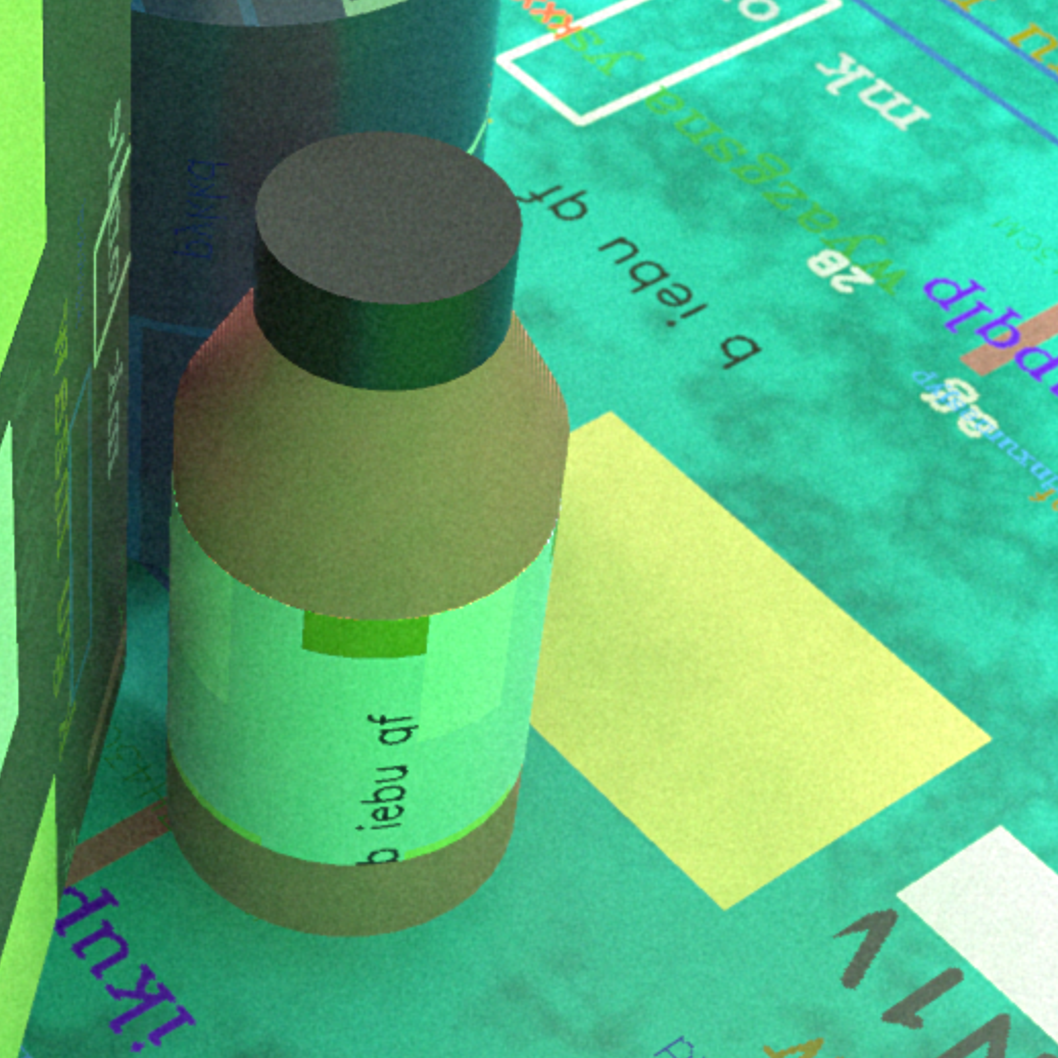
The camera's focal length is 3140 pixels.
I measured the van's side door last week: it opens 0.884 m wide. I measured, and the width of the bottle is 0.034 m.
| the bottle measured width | 0.034 m. |
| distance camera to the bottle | 0.267 m. |
